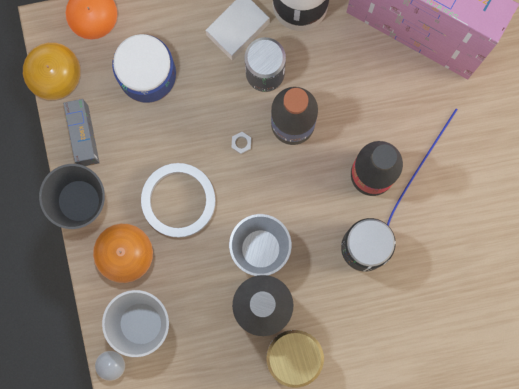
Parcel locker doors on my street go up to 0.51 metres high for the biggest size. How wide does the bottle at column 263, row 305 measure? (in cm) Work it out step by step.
Distance from the camera: about 204.4 cm
Edges: (241, 326), (283, 284)
Apparent size = sqrt((283 - 241)^2 + (326 - 284)^2) = 59 px
Focal length: about 1660 px
Actual size = distance from the camera * apparent size / focal length = 204.4 * 59 / 1660 = 7.3 cm
